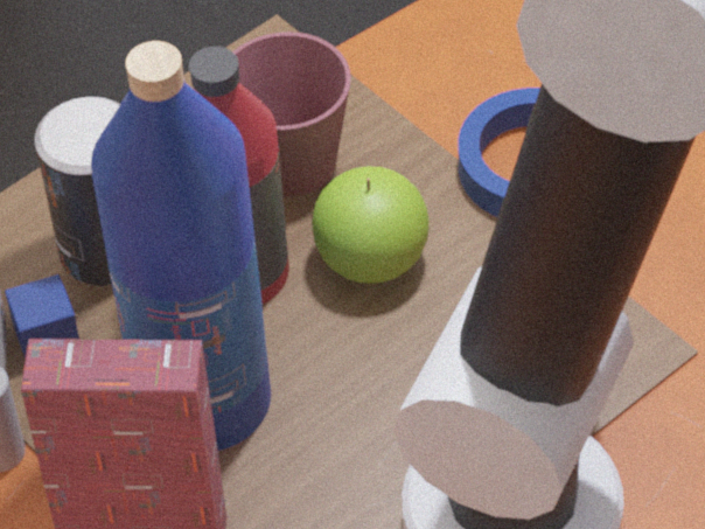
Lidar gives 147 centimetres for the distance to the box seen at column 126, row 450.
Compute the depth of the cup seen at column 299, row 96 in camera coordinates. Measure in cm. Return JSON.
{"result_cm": 178.1}
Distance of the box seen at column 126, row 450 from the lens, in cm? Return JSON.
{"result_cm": 147}
